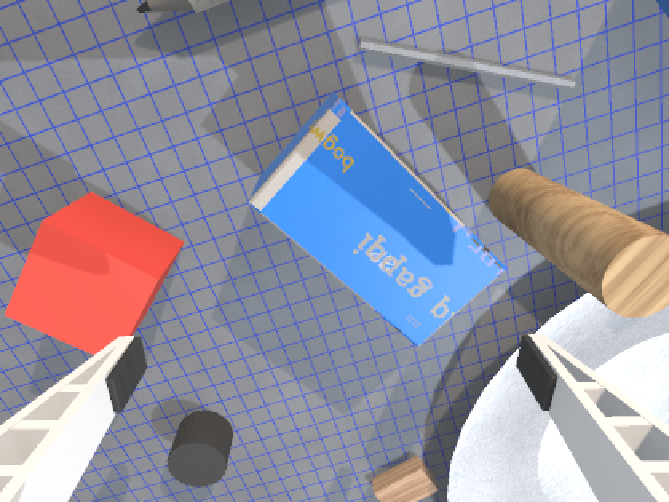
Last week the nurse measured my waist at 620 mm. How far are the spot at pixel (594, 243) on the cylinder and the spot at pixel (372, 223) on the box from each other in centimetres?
approx 6.2 cm

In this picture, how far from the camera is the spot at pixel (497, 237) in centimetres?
It's 20.1 cm away.

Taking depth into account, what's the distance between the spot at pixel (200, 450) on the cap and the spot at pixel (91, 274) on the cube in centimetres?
My estimate is 9.4 cm.

